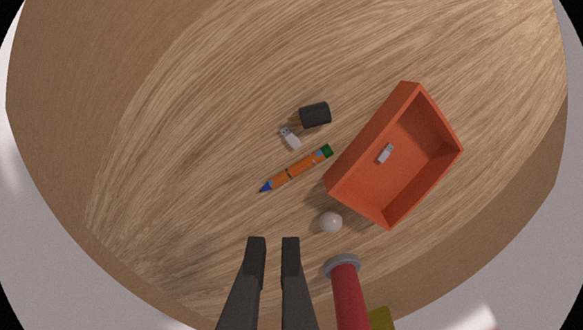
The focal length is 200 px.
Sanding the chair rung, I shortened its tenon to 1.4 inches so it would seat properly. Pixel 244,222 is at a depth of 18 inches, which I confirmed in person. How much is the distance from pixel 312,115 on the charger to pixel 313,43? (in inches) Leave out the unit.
5

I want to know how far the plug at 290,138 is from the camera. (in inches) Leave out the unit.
14

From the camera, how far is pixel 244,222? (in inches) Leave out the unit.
18

